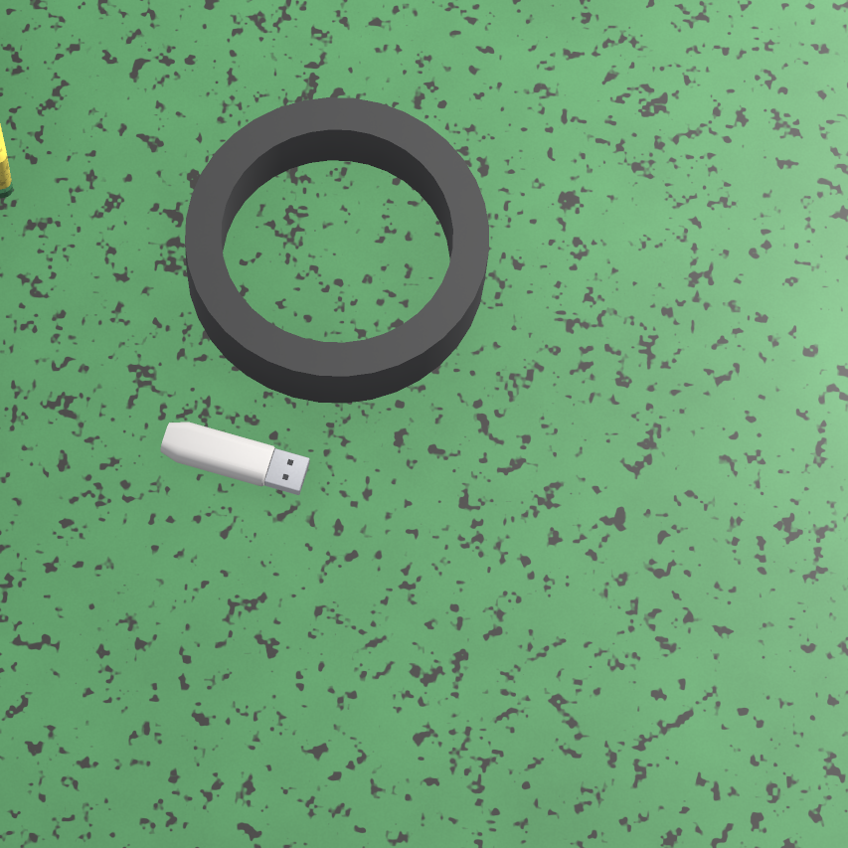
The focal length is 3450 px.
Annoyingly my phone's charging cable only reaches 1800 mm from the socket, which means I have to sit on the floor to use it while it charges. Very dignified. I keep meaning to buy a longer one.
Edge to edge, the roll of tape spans 99 mm.
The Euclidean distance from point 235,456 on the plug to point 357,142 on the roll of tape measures 116 mm.
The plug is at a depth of 1119 mm.
